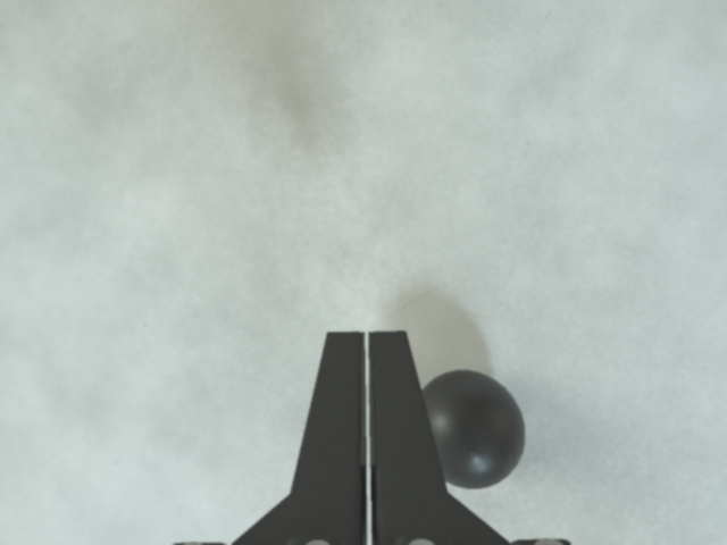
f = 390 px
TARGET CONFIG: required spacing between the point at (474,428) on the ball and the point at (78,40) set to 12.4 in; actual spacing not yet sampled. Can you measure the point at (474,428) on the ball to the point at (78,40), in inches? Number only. 9.1
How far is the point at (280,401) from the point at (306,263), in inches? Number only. 2.4
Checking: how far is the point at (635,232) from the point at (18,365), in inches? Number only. 11.1
